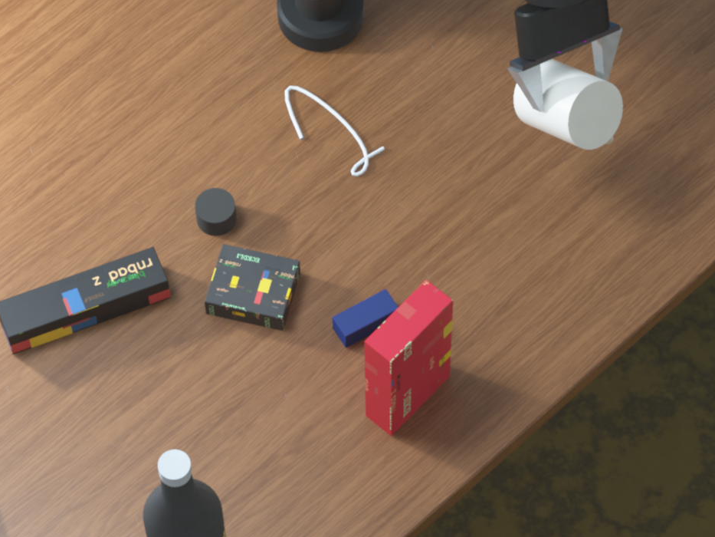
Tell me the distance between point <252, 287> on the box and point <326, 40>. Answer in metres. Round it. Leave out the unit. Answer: 0.3
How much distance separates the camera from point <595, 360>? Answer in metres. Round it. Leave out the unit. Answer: 2.8
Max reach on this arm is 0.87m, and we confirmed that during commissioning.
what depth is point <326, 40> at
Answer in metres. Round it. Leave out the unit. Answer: 3
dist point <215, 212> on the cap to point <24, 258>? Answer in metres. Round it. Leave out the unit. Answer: 0.2
